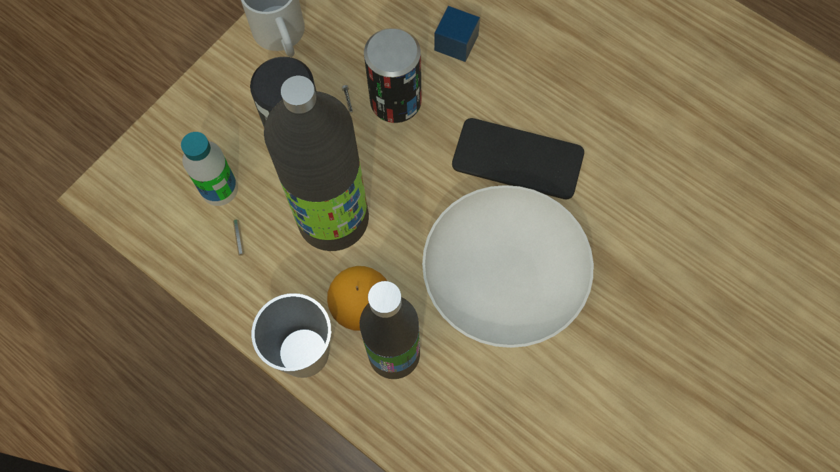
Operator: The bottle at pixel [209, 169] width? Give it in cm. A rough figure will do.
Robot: 4cm
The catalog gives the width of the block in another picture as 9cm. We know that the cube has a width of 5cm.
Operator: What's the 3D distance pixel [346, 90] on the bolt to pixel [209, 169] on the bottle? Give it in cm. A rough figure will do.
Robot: 23cm
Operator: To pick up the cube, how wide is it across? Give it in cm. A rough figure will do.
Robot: 5cm
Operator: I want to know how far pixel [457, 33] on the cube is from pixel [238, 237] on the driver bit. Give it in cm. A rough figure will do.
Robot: 37cm
